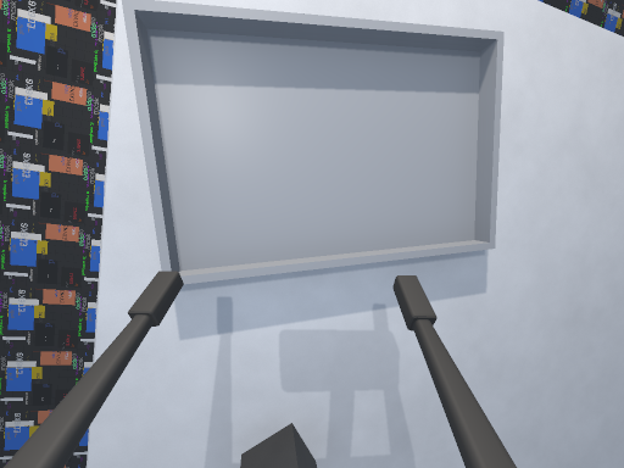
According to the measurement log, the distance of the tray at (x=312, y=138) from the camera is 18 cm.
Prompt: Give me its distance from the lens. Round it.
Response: 18 cm

